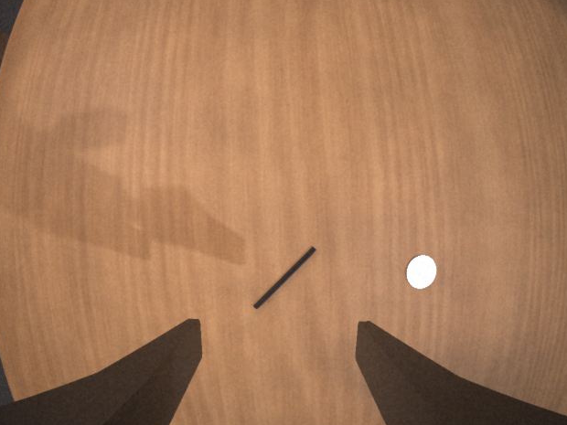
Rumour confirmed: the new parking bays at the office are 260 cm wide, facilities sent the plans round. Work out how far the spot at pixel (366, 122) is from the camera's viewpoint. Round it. About 22 cm.
